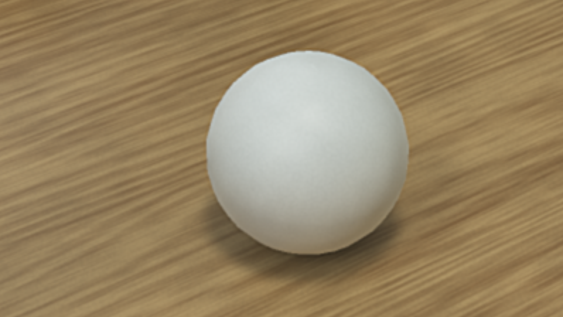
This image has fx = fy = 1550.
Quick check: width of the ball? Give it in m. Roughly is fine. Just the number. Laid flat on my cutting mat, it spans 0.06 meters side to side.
0.06
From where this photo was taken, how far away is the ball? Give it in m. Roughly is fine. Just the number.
0.44
